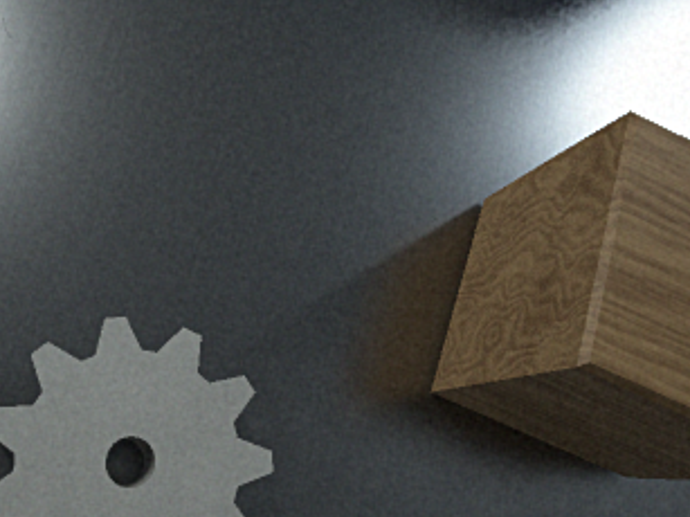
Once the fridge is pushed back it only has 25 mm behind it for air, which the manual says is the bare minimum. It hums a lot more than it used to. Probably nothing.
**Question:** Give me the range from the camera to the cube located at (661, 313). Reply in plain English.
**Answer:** Estimated at 142 mm.

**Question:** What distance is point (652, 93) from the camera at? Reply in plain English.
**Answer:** The camera is 235 mm from point (652, 93).

